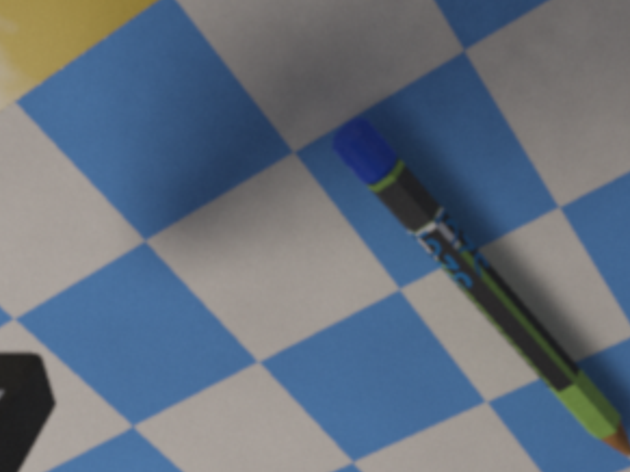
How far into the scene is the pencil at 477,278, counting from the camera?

14.6 cm.

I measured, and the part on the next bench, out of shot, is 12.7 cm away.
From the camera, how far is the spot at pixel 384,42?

13.3 cm.

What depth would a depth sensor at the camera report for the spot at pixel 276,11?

13.3 cm.

